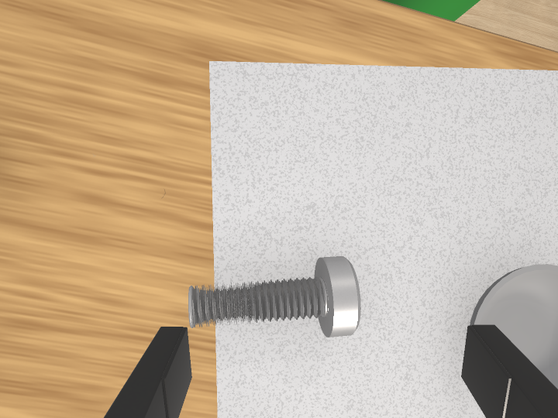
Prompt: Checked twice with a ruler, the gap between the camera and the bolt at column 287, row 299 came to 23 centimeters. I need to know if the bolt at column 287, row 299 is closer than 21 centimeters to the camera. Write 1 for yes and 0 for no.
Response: 0

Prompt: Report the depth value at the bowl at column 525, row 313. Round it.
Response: The bowl at column 525, row 313 is at a depth of 28 centimeters.

